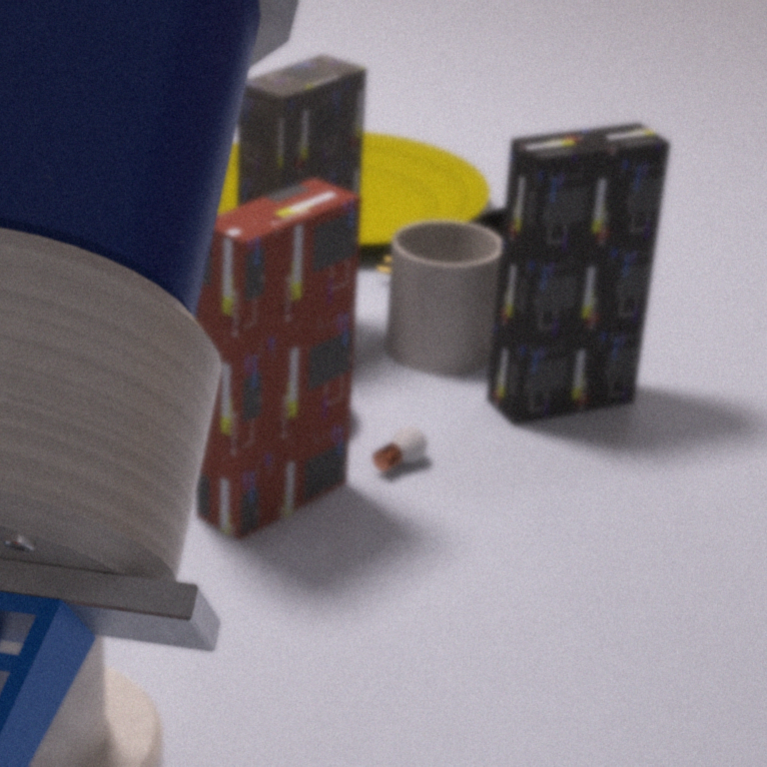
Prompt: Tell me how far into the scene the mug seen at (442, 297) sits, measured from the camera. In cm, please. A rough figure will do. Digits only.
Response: 118

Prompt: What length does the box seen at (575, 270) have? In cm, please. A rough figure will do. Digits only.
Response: 19

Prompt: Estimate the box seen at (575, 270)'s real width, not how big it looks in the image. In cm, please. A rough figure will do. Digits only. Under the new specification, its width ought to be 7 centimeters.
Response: 10

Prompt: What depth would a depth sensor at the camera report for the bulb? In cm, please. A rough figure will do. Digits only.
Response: 108

